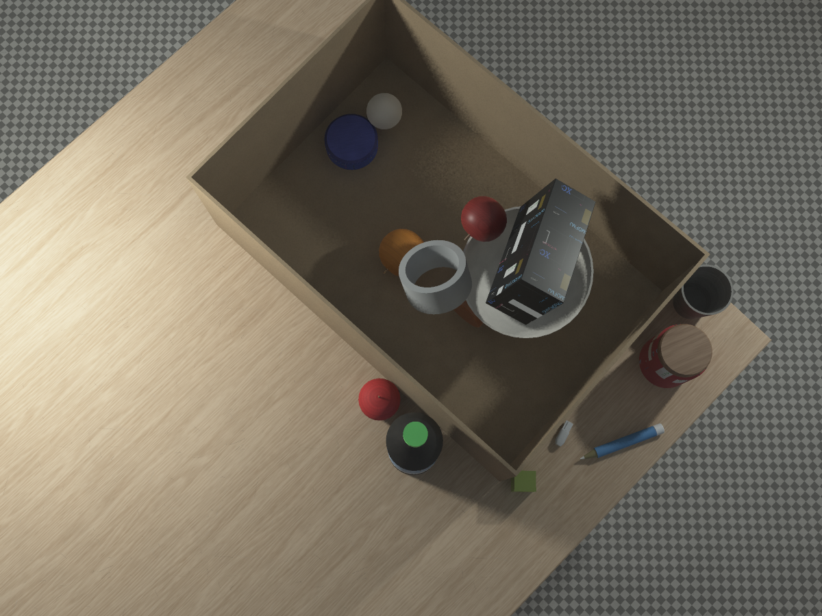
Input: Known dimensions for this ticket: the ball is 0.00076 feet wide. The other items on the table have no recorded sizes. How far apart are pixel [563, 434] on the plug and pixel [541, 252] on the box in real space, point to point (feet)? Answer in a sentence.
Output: I get 1.1 feet.
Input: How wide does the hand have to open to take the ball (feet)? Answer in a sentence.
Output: About 0.2 feet, going by the photo. Is 0.00076 feet a typo?
